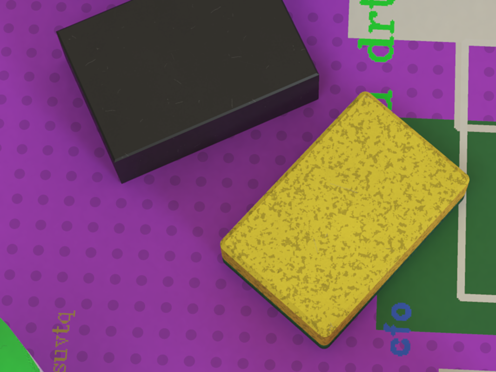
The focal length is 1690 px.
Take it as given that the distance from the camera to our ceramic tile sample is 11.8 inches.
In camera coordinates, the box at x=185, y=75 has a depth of 26.5 inches.
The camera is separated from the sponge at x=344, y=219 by 26 inches.
